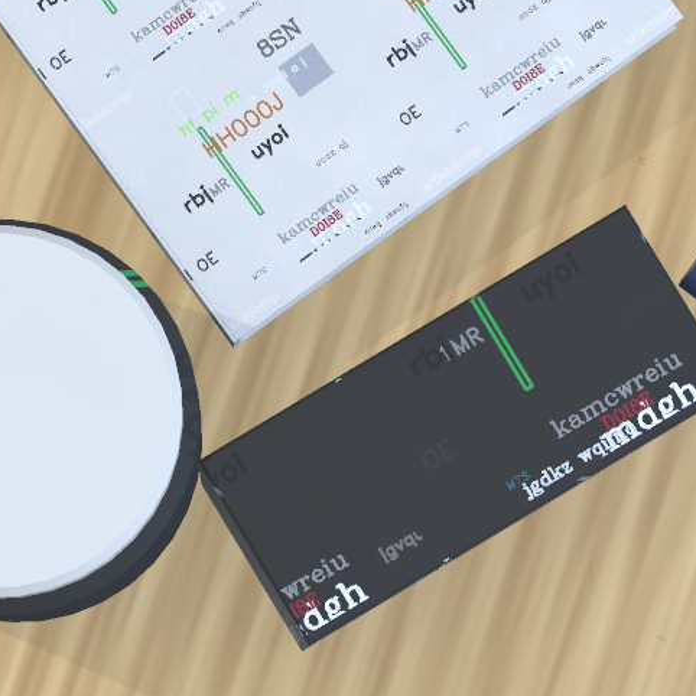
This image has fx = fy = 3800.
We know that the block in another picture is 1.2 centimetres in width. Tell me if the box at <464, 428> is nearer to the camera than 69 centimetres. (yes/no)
No.
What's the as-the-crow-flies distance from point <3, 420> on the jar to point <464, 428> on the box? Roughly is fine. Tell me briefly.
Roughly 10 centimetres.
